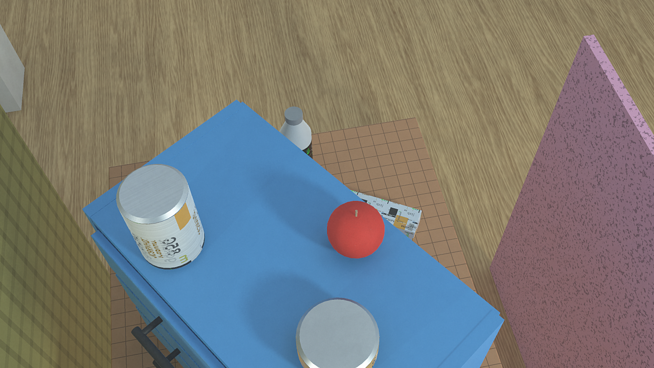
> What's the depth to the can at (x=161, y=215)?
Around 0.669 m.
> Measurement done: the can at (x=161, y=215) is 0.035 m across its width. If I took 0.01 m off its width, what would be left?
That would be 0.025 m.
